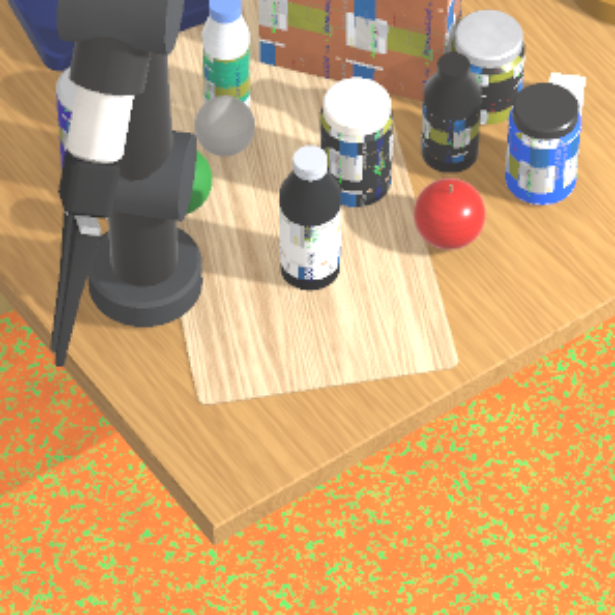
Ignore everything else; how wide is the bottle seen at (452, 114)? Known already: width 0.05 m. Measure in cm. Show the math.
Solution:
True size = 5.0 cm (as stated)
So the width is 5.0 cm.
